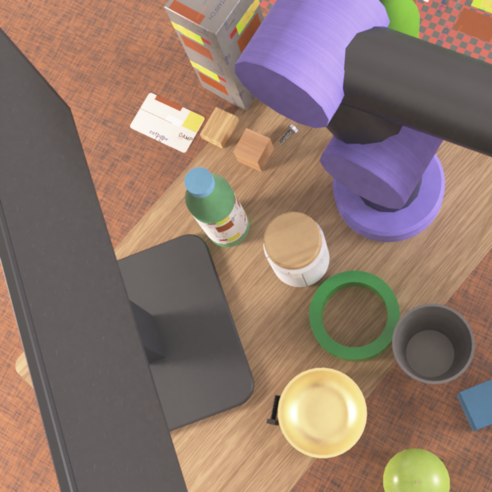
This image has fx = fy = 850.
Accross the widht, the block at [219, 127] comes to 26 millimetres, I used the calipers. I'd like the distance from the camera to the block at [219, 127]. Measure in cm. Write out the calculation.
Physical size ≈ 2.6 cm (your figure)
Endpoints: (208, 120), (230, 134)
Size in the image = √((230 - 208)² + (134 - 120)²) = 26 px
Depth = focal length × physical size / size in the image = 850 × 2.6 / 26 = 85.0 cm
